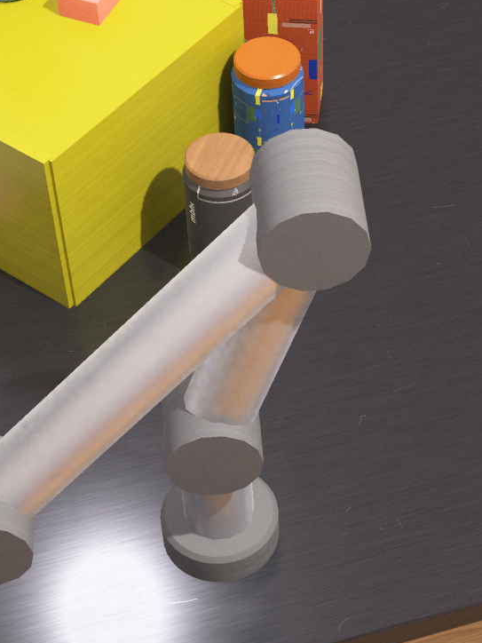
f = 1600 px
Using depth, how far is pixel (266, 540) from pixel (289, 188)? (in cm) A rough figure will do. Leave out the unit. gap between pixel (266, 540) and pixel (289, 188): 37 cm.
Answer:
37
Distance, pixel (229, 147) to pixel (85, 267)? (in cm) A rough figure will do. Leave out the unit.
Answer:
18
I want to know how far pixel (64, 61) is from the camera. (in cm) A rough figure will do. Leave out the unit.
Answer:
145
